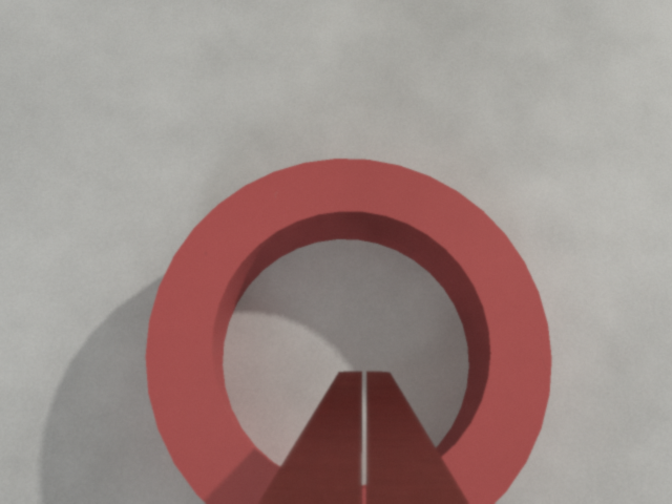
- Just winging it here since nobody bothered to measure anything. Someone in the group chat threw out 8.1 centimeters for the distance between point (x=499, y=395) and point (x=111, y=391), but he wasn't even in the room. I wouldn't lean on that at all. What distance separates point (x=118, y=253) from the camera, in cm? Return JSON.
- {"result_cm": 19.9}
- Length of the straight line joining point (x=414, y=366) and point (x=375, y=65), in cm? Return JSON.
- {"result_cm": 11}
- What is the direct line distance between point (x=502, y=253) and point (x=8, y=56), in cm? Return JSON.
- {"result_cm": 18.1}
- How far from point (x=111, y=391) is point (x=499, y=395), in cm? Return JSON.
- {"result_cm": 11.2}
